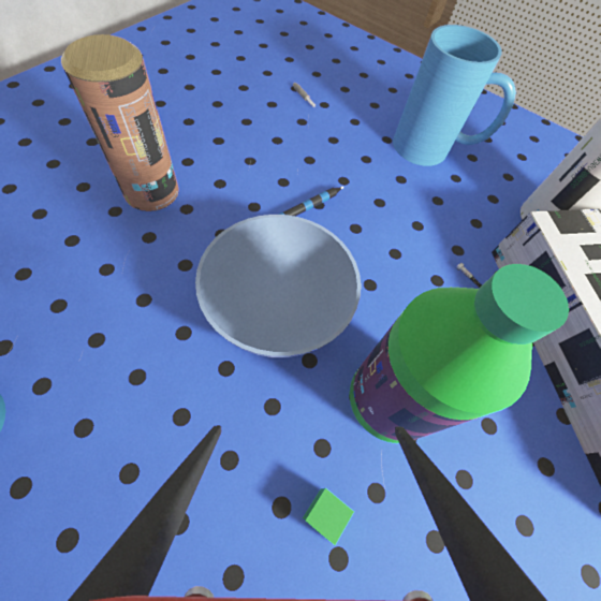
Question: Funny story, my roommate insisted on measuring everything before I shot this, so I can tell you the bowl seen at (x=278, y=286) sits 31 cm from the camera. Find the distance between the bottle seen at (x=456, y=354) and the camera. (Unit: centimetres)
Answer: 15

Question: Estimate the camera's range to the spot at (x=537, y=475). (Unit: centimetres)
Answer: 26

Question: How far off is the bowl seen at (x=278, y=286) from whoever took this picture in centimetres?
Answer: 31

